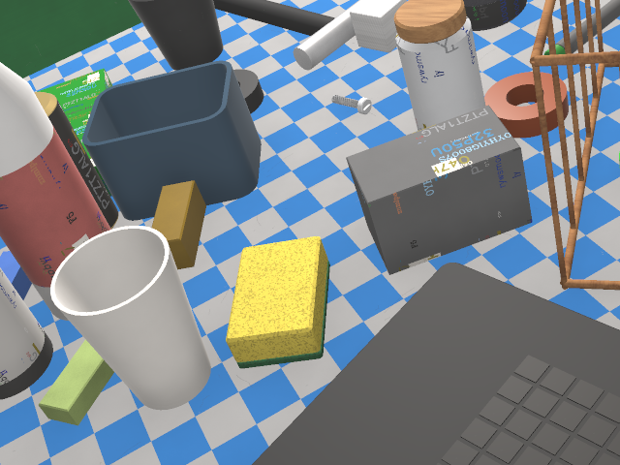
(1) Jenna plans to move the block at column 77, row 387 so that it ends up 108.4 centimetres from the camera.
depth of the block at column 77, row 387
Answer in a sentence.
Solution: That's 66.3 centimetres.
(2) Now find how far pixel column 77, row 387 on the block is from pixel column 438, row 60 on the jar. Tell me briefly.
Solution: Estimated: 36.6 centimetres.
